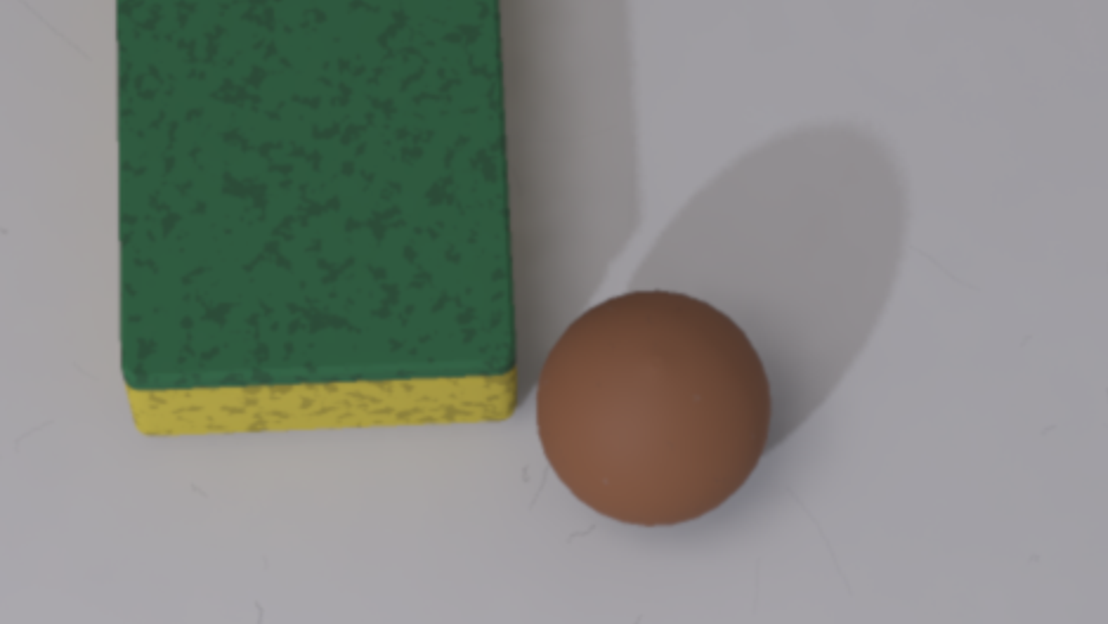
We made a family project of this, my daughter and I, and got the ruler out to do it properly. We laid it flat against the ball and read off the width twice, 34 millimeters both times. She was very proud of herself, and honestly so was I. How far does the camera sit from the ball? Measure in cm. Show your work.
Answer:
Real size: about 3.4 cm (from the question)
Edge pixels: (570, 490), (735, 324)
Size in pixels = sqrt((735 - 570)^2 + (490 - 324)^2) = 234 px
Focal length: about 4160 px
Depth = focal length * real size / size in pixels = 4160 * 3.4 / 234 = 60.4 cm
